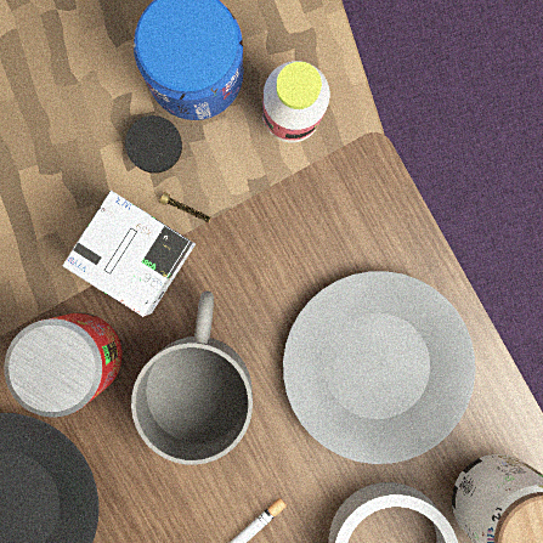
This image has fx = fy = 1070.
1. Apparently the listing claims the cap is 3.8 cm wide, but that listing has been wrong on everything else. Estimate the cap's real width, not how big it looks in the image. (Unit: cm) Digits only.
4.5
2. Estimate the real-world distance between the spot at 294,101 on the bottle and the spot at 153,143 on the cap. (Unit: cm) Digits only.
15.4
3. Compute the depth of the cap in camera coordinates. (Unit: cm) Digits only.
82.7
